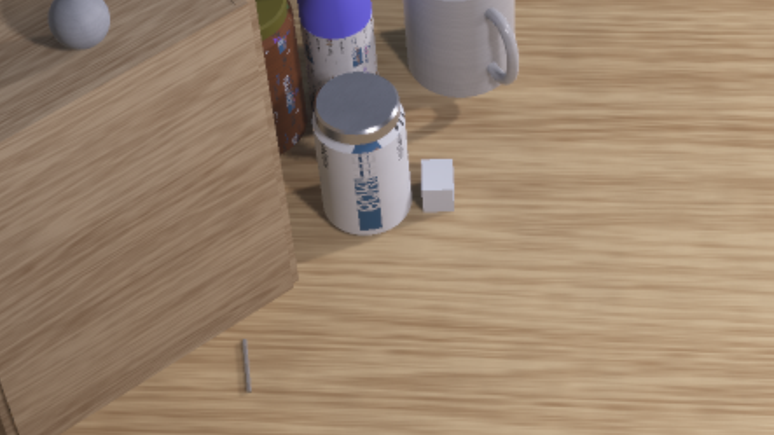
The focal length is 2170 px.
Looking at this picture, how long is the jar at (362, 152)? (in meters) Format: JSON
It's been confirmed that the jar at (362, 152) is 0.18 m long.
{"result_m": 0.18}
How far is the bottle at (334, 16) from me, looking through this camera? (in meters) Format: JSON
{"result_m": 2.33}
